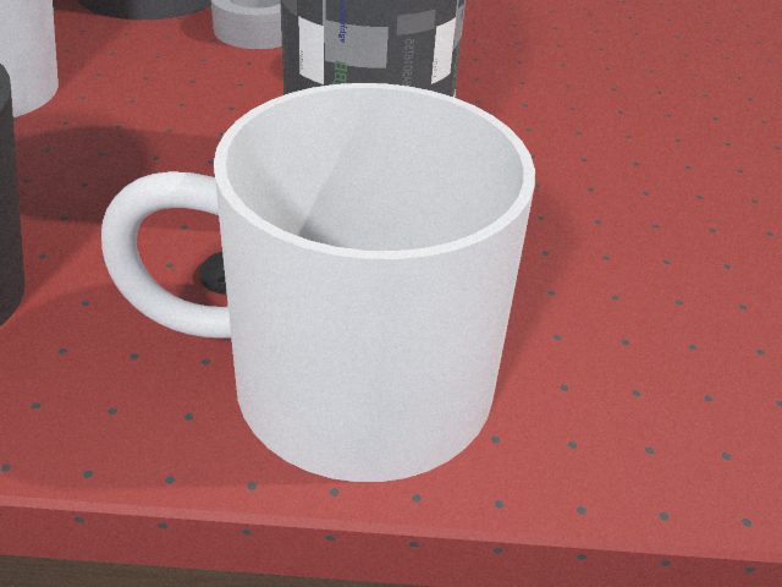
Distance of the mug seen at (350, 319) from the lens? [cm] roughly 20.6 centimetres
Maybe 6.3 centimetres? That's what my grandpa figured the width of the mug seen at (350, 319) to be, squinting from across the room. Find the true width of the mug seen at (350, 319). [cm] roughly 11.8 centimetres
